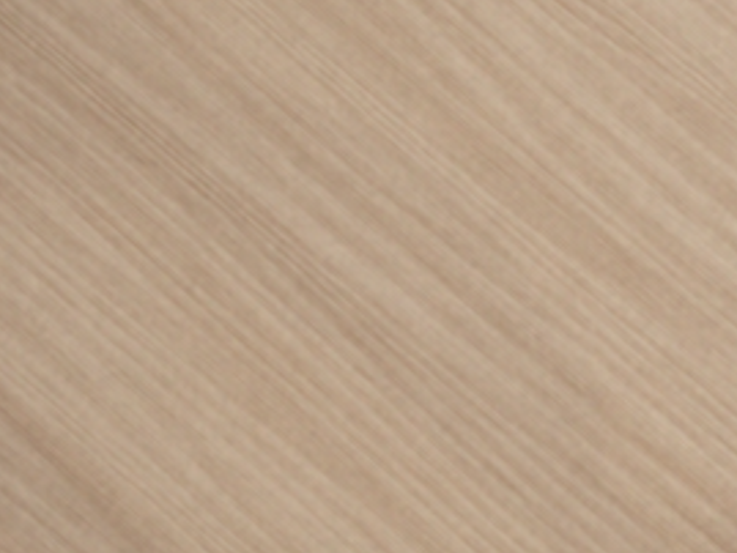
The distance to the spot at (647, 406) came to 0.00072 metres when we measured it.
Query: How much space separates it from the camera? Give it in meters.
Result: 0.00072 metres can't be right. It looks like about 0.148 metres.
